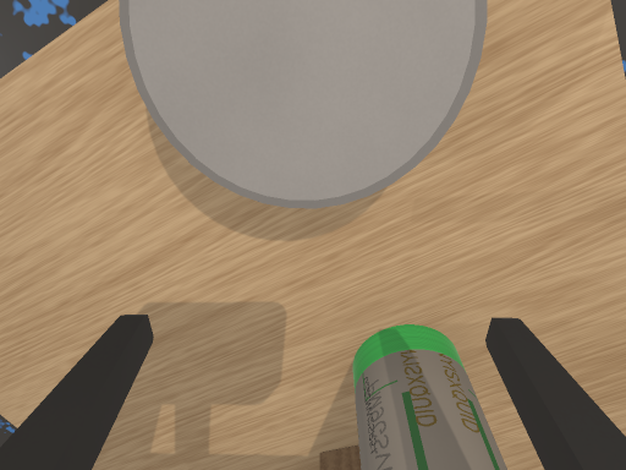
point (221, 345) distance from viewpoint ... 18 centimetres
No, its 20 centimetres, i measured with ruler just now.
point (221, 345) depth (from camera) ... 20 centimetres
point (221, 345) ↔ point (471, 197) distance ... 14 centimetres
